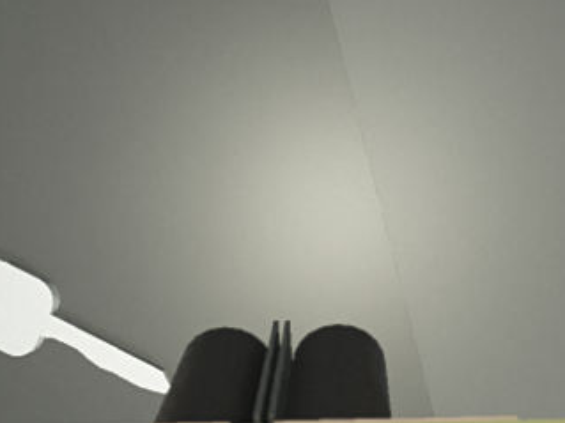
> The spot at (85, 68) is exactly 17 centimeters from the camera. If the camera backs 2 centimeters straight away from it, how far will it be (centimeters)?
19 centimeters
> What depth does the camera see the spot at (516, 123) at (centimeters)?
~15.7 centimeters
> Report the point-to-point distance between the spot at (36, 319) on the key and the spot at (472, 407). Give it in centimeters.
~10.4 centimeters
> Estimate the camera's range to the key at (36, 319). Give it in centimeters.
~17 centimeters
